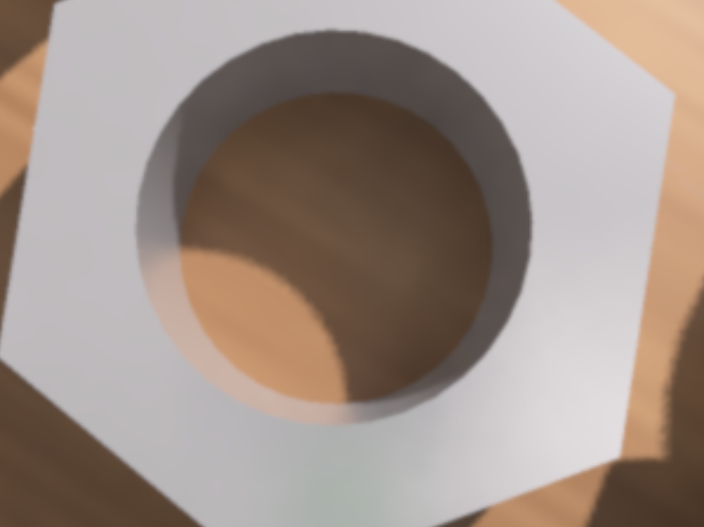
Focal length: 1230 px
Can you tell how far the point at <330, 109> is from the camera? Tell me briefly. Its depth is about 97 mm.
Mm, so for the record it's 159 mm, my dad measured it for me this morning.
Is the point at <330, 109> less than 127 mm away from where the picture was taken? Nope
